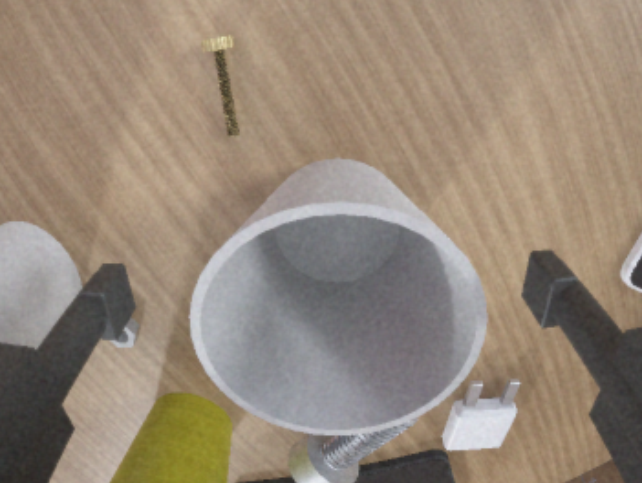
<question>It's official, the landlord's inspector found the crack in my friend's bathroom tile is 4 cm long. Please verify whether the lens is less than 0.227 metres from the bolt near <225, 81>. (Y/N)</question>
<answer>Y</answer>
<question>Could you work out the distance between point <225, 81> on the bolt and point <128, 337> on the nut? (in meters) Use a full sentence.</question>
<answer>Going straight from point <225, 81> on the bolt to point <128, 337> on the nut covers 0.137 metres.</answer>
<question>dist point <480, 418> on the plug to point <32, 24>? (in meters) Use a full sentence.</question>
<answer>The 3D distance between point <480, 418> on the plug and point <32, 24> comes to 0.293 metres.</answer>
